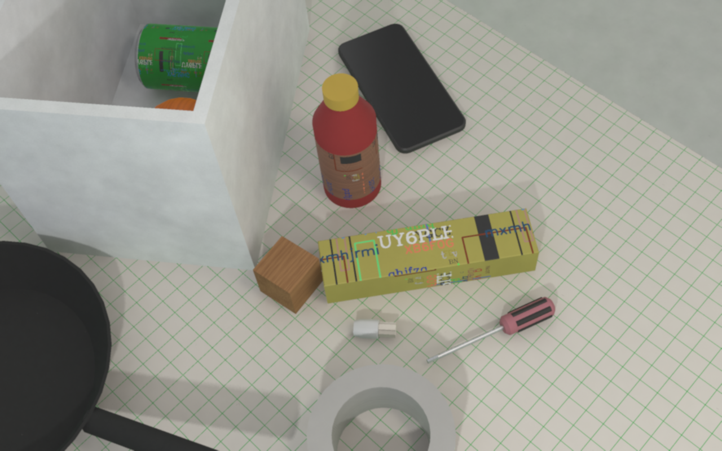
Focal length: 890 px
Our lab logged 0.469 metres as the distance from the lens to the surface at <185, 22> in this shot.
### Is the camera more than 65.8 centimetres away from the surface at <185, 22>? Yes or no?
no

